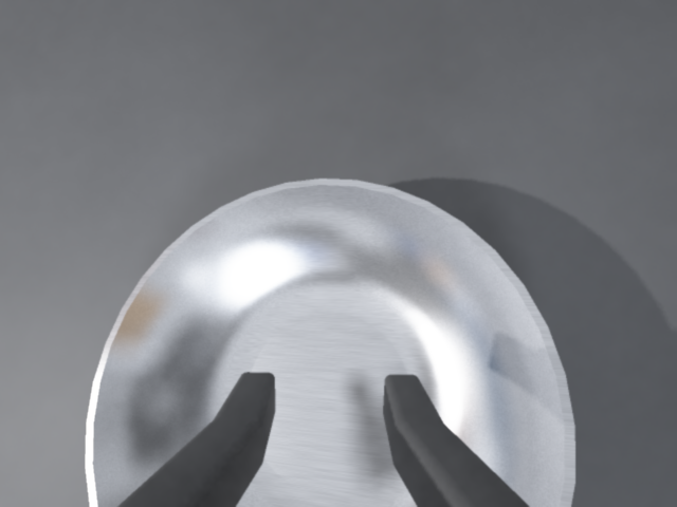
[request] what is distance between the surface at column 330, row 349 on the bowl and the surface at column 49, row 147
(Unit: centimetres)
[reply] 24.6 centimetres
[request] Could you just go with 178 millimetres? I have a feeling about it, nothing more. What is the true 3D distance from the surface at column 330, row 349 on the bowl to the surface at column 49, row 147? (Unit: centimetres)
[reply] 24.6 centimetres
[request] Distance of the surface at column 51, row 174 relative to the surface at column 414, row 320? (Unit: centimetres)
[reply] 25.7 centimetres
